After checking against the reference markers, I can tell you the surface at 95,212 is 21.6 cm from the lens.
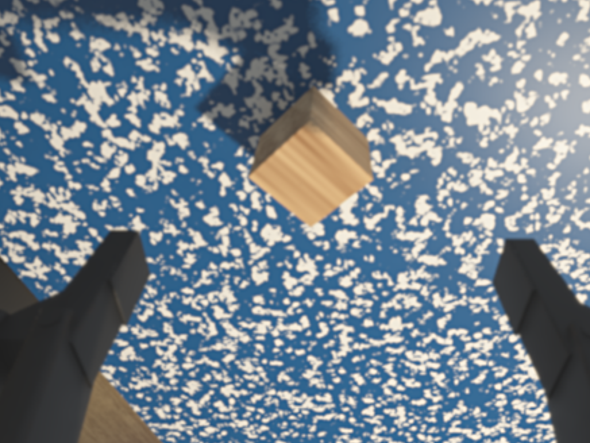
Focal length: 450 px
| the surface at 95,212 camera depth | 21.6 cm. |
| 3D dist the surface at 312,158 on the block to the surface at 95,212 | 11.8 cm. |
